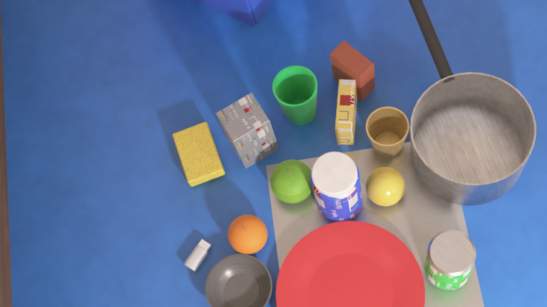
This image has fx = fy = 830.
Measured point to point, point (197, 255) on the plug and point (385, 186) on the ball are 0.3 m apart.
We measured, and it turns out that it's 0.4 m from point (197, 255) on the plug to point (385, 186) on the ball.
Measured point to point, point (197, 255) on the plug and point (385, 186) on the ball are 0.4 m apart.
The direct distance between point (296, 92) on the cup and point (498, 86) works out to 0.4 m.
